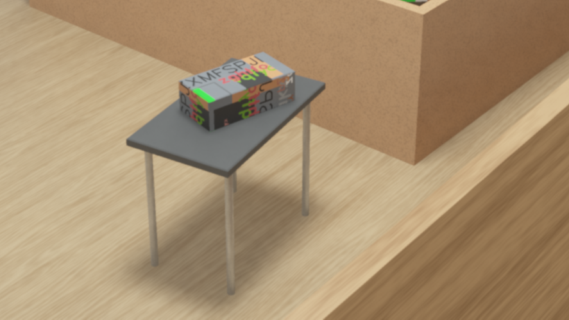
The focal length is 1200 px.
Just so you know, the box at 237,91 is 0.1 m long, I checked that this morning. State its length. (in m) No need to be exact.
0.1
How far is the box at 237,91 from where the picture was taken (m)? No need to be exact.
0.97
